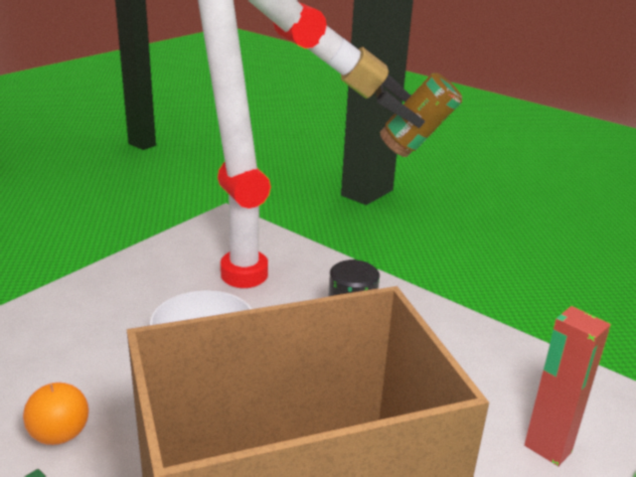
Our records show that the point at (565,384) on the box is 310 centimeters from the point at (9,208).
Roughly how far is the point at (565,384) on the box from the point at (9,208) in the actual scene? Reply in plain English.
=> The direct distance between the point at (565,384) on the box and the point at (9,208) works out to 310 centimeters.
